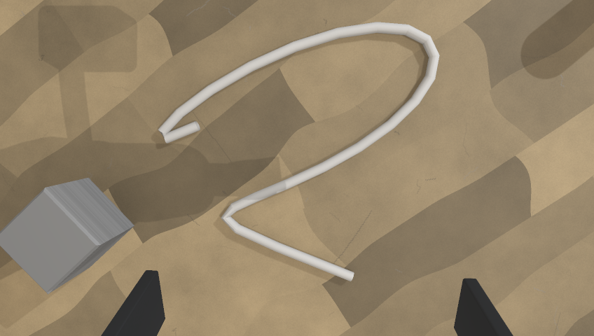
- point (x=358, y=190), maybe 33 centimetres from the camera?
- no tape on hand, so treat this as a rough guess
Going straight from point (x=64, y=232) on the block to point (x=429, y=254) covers 23.5 centimetres.
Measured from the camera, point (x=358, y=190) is 25.9 centimetres away.
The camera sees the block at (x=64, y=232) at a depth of 22.1 centimetres.
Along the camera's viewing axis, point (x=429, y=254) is 26.2 centimetres out.
